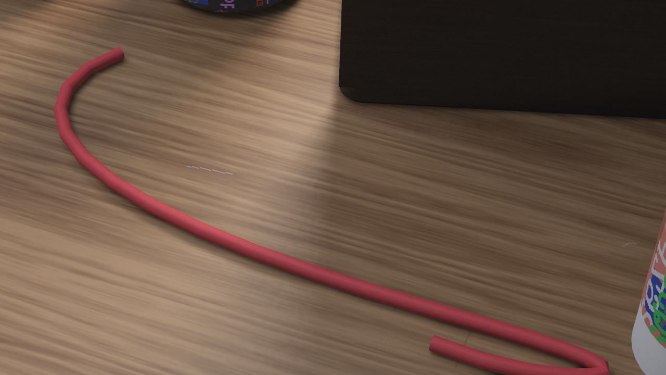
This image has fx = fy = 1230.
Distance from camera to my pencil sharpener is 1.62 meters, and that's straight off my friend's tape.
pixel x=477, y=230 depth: 0.393 meters
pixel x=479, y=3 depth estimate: 0.405 meters
